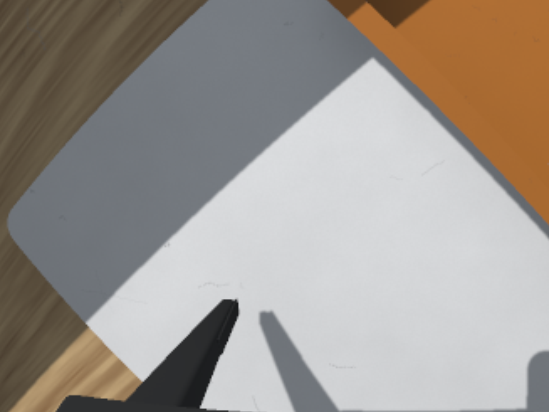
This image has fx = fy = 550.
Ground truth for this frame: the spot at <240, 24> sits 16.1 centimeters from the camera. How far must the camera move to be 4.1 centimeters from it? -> 12 centimeters
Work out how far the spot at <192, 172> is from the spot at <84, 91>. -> Approximately 4.8 centimeters
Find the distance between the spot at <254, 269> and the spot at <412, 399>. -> Approximately 7.5 centimeters
